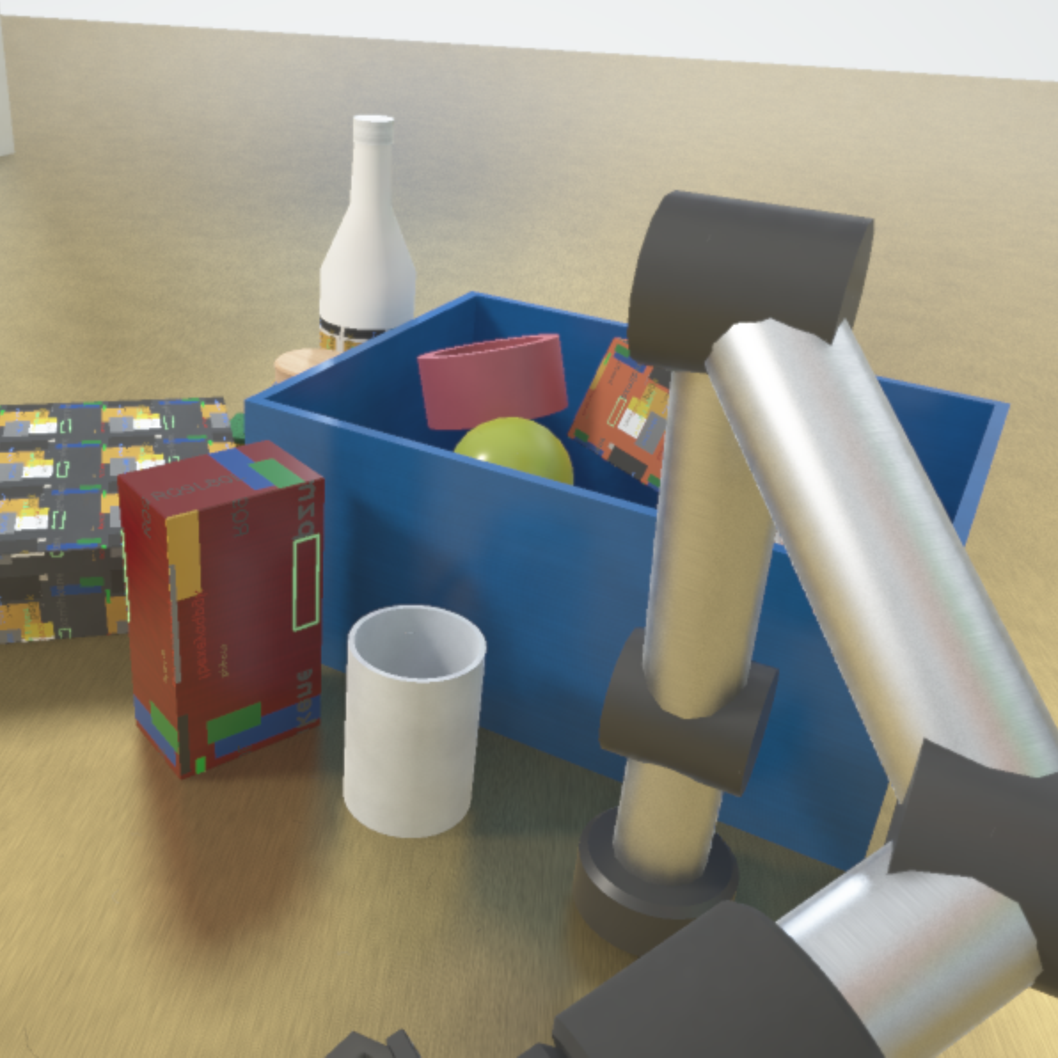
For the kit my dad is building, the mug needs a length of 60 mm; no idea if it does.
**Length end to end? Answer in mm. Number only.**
122

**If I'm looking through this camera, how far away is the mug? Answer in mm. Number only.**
567

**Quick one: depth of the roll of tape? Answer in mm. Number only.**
735

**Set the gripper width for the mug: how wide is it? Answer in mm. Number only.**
67

